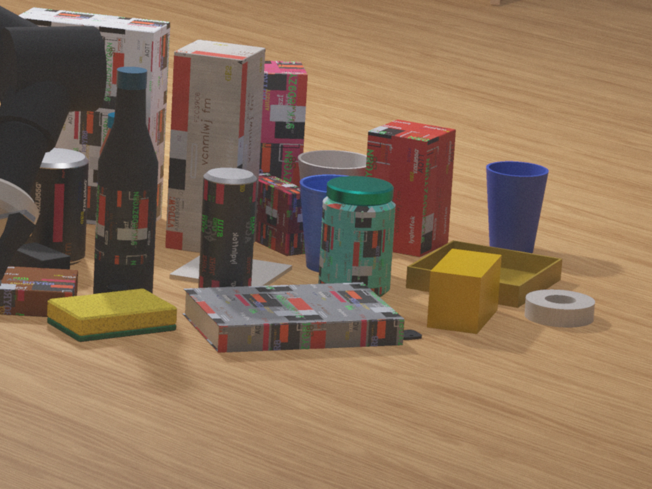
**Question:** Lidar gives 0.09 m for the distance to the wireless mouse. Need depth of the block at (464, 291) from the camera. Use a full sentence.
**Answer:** The z-distance from the camera to the block at (464, 291) is 3.17 m.

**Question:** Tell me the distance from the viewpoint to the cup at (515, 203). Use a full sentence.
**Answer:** Relative to the camera, the cup at (515, 203) sits at a depth of 3.44 m.

